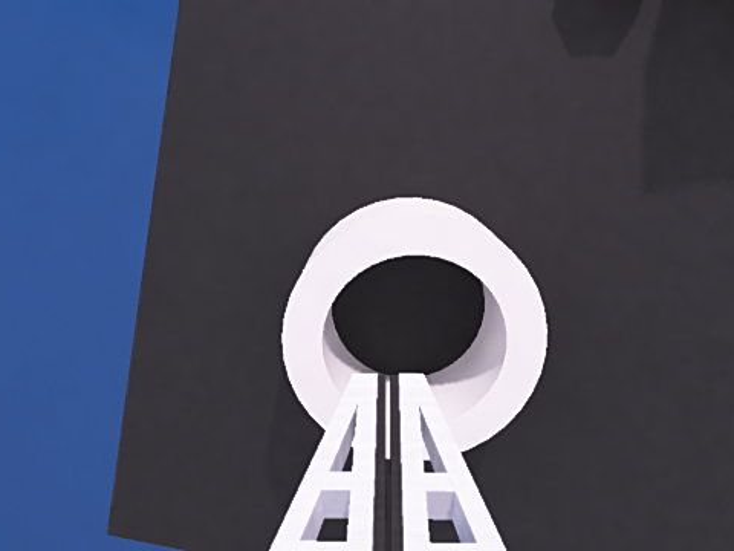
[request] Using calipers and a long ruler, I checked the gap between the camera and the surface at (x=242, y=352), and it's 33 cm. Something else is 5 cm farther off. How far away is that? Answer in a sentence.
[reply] That comes to 38 cm.
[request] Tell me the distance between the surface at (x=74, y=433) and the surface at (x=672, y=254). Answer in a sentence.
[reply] The Euclidean distance from the surface at (x=74, y=433) to the surface at (x=672, y=254) measures 138.3 cm.
